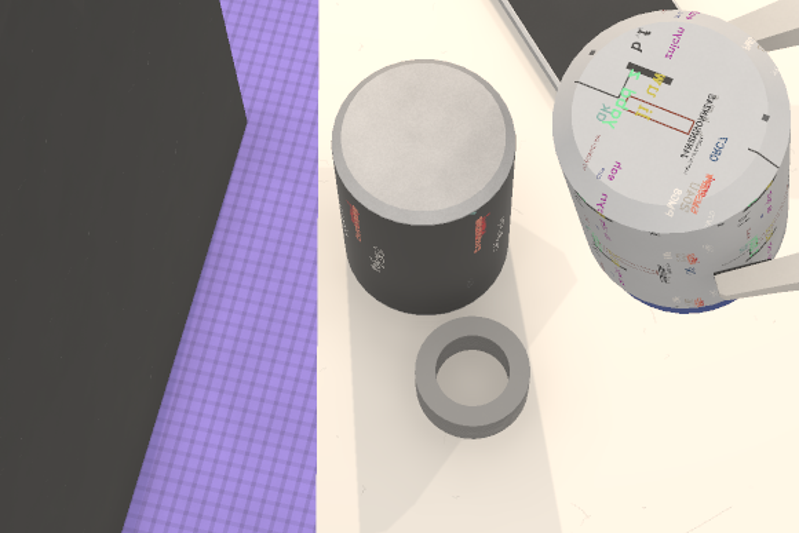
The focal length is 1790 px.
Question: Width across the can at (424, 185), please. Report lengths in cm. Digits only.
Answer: 7

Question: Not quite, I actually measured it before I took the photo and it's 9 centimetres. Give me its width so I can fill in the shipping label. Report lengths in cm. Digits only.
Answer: 9

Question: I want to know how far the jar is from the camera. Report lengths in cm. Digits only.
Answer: 62

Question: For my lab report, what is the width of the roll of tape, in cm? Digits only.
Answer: 6

